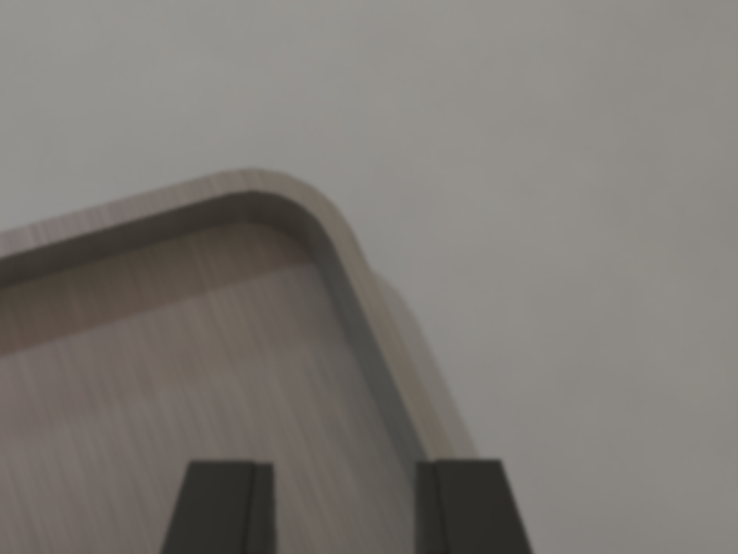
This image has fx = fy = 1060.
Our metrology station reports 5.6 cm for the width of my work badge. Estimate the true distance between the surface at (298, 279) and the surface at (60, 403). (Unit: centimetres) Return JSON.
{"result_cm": 6}
